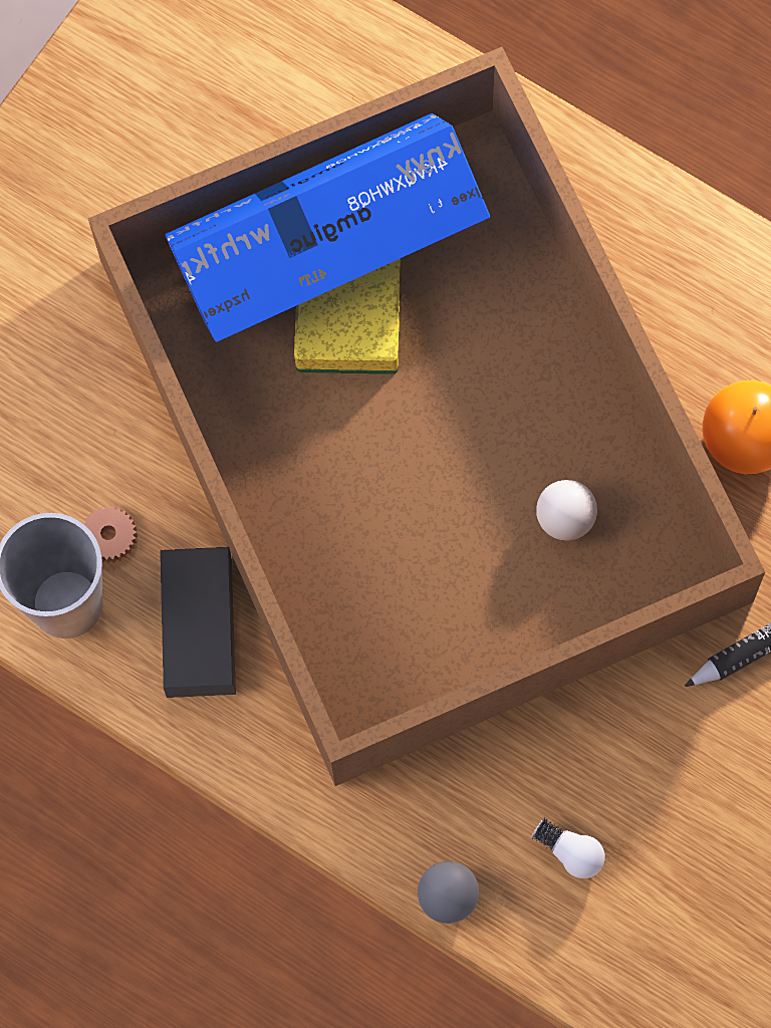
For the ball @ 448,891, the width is 0.04 metres.
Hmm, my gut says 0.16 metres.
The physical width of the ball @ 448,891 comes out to 0.04 metres.
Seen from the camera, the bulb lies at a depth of 1.86 metres.
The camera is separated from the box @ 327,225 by 1.89 metres.
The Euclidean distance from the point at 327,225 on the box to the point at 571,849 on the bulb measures 0.43 metres.
